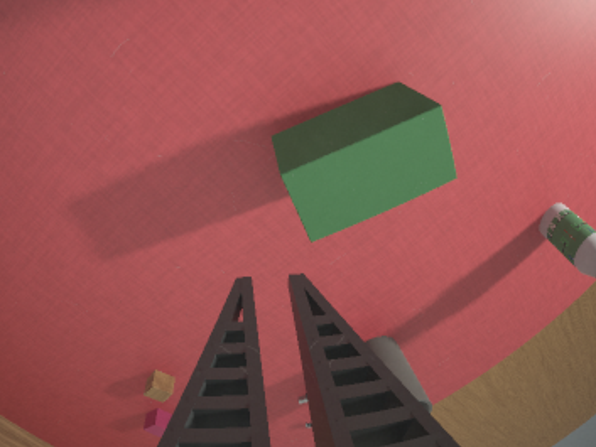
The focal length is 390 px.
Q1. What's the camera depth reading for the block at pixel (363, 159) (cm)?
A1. 23.7cm

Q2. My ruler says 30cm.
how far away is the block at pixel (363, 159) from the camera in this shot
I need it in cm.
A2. 30cm

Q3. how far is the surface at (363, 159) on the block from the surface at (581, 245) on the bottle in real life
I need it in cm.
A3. 35.5cm

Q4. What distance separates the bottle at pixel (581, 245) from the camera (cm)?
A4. 42cm

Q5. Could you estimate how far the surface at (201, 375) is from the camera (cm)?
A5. 9.6cm

